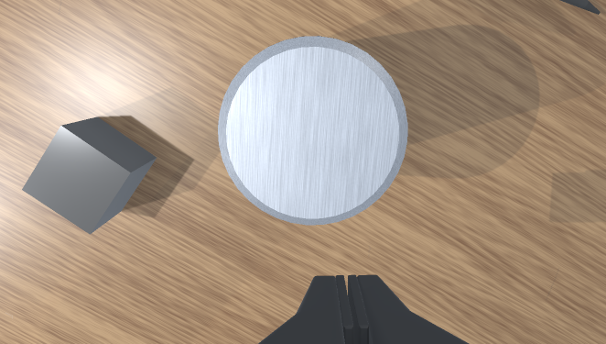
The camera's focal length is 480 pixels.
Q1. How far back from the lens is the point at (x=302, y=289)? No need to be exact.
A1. Around 32 cm.

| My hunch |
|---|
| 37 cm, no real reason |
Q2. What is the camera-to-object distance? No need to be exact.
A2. Around 32 cm.

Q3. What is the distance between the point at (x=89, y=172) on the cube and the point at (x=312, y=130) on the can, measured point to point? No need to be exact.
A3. Around 14 cm.

